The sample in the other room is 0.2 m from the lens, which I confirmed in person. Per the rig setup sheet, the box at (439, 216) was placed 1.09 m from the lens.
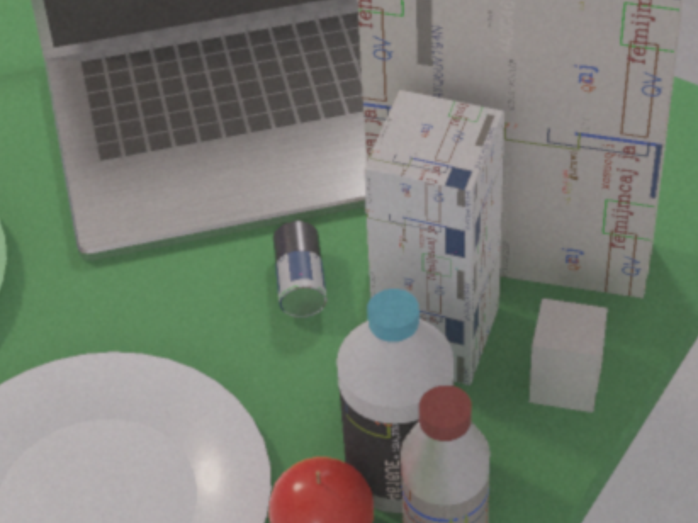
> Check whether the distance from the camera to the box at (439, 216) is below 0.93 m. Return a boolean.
False
